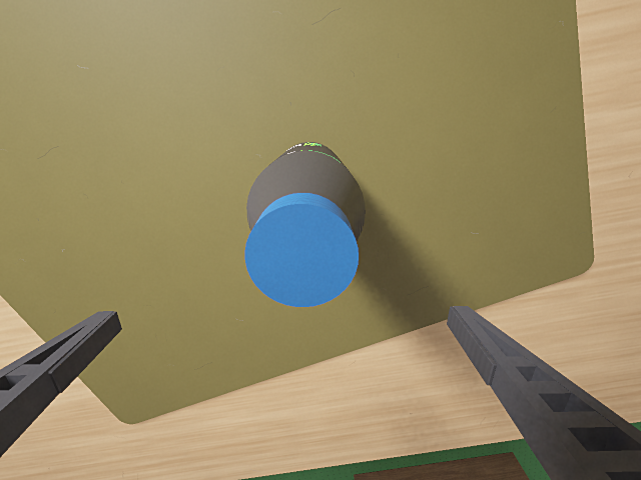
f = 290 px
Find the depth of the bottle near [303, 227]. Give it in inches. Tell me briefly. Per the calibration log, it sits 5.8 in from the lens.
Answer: 5.8 in, as you mentioned.
